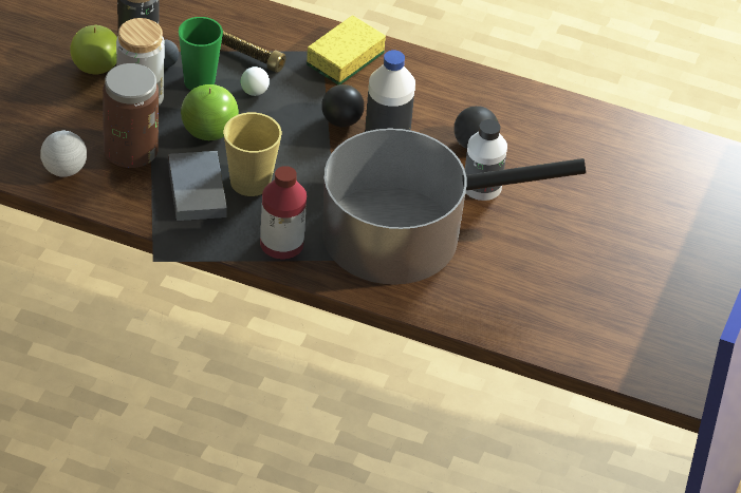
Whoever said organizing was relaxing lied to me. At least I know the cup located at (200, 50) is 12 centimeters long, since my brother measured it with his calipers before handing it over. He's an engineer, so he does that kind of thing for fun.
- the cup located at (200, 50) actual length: 12 centimeters
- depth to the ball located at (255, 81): 489 centimeters
